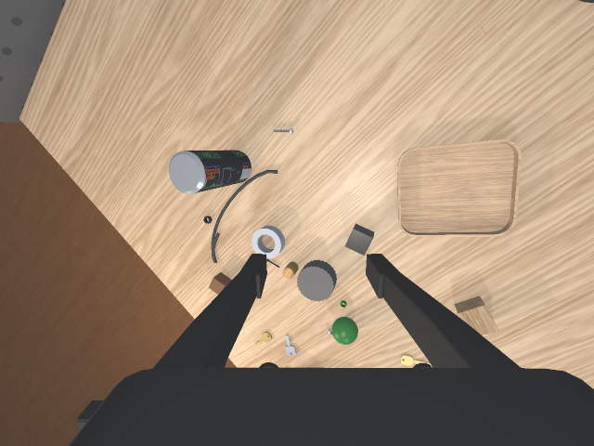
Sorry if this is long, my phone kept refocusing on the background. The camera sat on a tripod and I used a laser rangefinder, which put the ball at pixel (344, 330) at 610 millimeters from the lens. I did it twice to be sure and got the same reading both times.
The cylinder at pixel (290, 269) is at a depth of 630 millimeters.
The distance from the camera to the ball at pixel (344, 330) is 610 millimeters.
